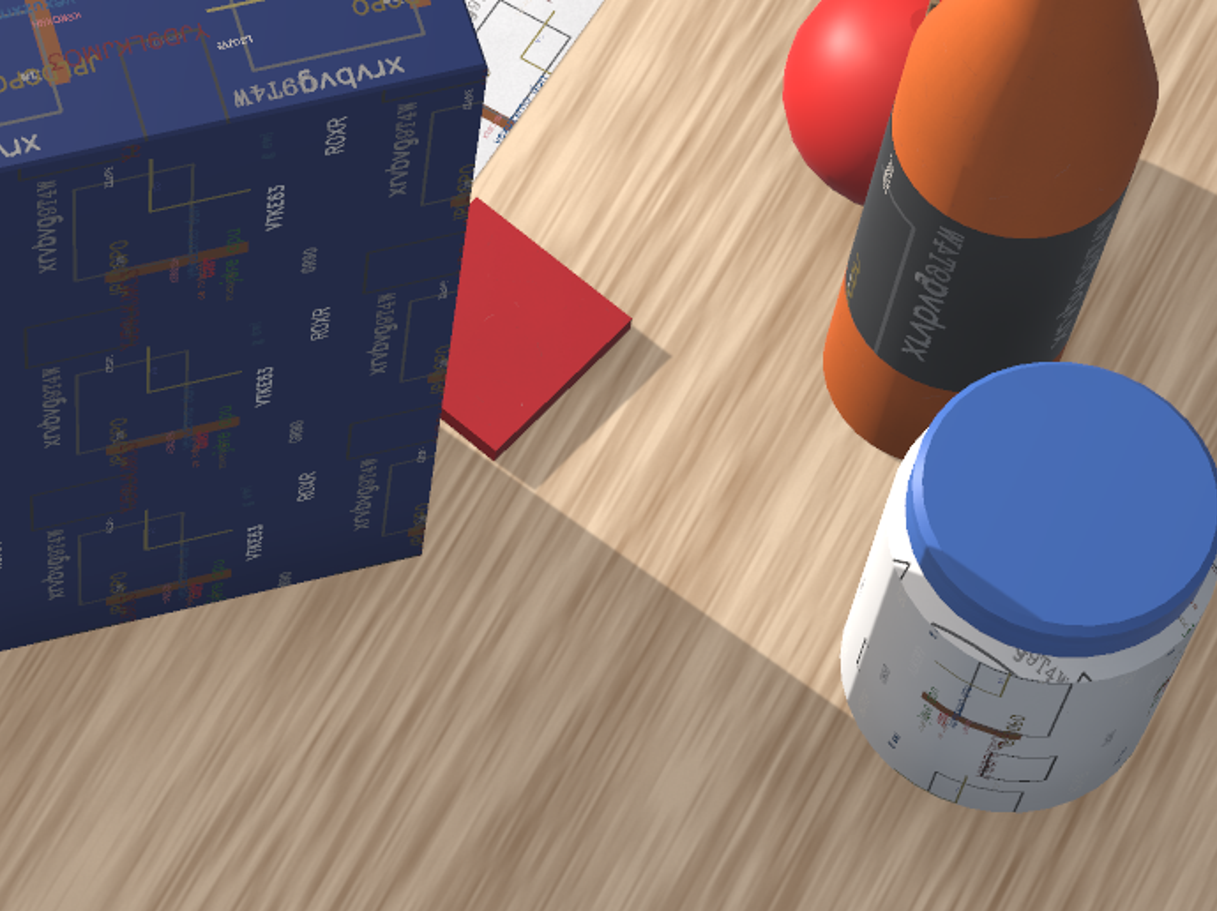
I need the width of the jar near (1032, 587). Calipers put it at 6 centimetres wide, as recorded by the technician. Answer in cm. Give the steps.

Real span ≈ 6.0 cm, as given
Answer: 6.0 cm
